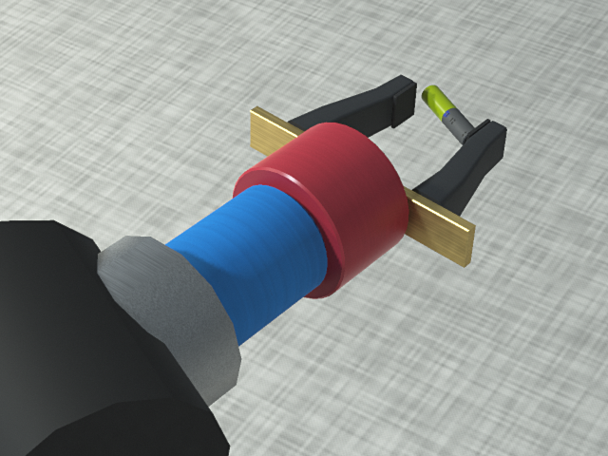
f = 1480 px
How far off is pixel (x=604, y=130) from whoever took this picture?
121.6 cm

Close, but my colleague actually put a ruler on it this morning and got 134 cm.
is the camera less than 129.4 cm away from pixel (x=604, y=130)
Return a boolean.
false

